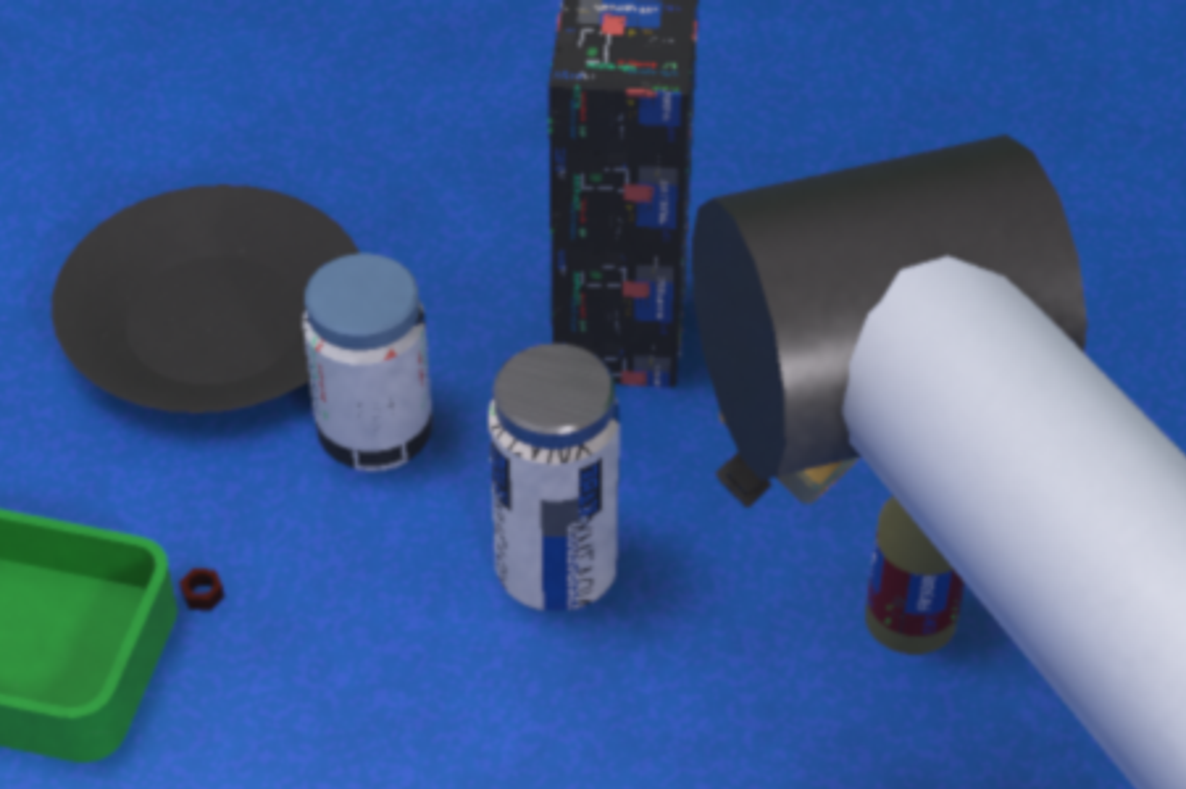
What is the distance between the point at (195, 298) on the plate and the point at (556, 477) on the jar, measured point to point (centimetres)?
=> Roughly 31.3 cm.
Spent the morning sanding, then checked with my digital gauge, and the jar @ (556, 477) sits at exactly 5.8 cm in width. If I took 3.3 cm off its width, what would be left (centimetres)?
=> 2.5 cm.
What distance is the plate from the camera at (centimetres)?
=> Roughly 139 cm.
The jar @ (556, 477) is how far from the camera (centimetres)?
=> Roughly 117.6 cm.
